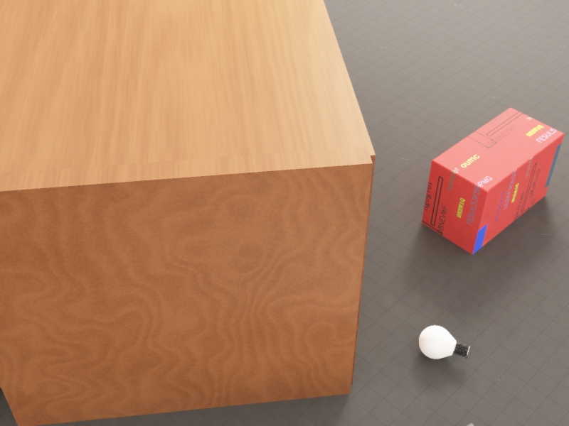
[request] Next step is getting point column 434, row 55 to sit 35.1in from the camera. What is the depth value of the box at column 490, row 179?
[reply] The box at column 490, row 179 sits about 26.7in away.
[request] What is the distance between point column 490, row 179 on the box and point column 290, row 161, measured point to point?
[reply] Close to 11.6in.
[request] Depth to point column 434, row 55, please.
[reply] Looks like 39.2in.
